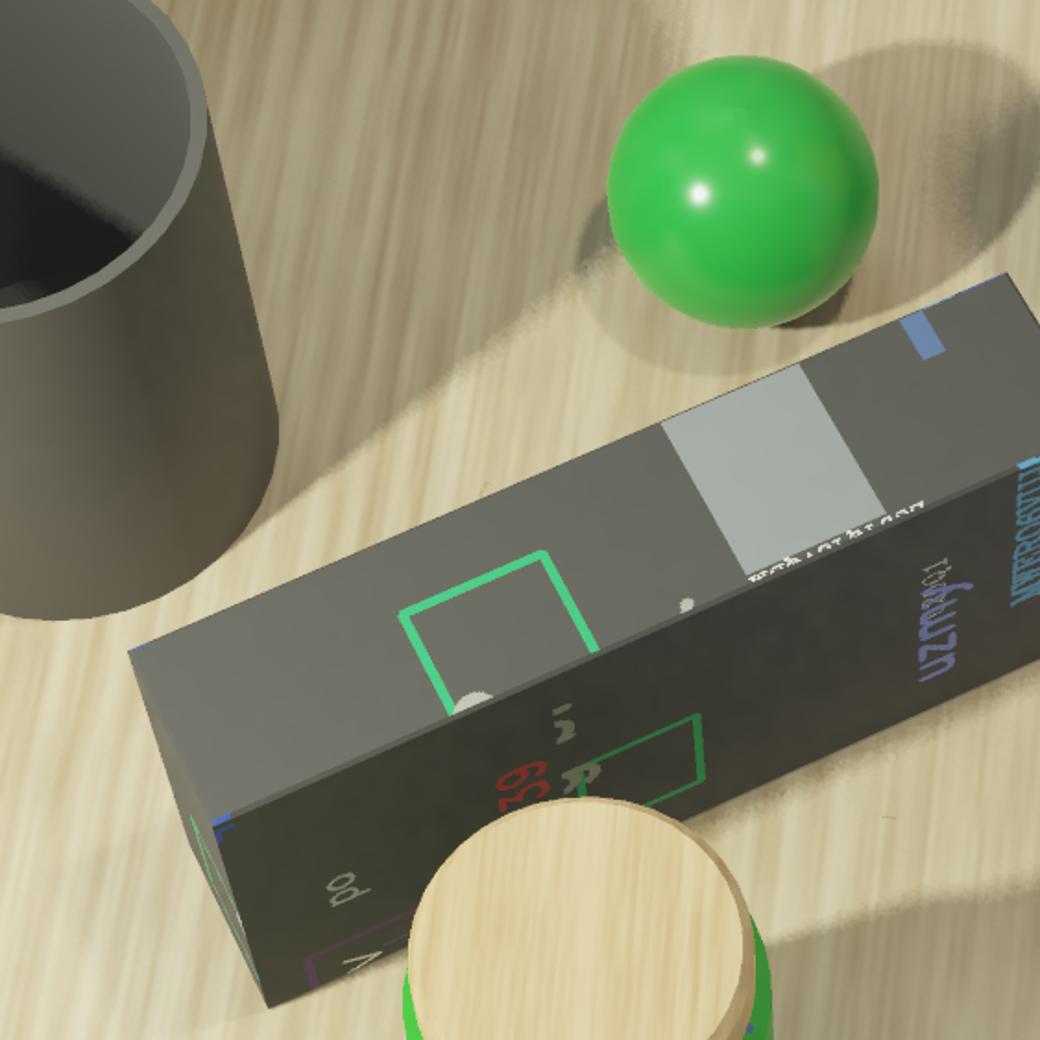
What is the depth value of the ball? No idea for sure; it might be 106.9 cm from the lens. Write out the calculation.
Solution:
Real size: about 5.5 cm
Opposite edges: (608, 192), (878, 192)
Size in the image = 878 - 608 = 270 px
Focal length: about 4330 px
Depth = focal length * real size / size in the image = 4330 * 5.5 / 270 = 88.2 cm
